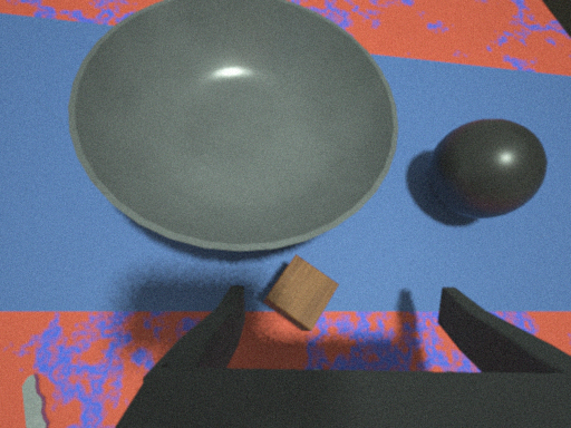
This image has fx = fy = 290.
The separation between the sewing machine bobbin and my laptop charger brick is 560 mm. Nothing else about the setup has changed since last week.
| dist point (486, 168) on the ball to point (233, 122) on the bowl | 153 mm. |
